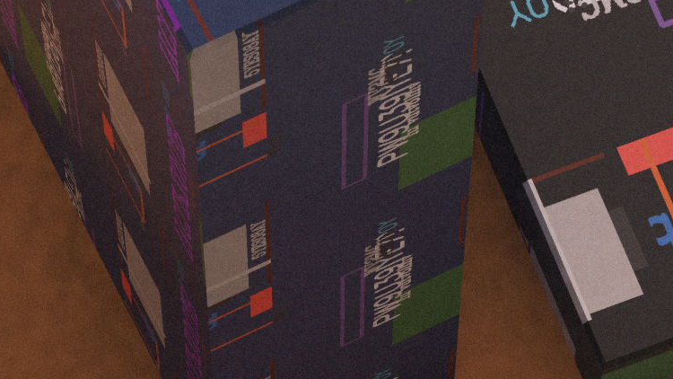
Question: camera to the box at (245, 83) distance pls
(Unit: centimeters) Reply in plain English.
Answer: The camera sees the box at (245, 83) at a depth of 57.8 cm.

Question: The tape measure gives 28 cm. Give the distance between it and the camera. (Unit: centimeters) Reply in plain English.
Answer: The distance between the lens and the box at (245, 83) is 28 cm.

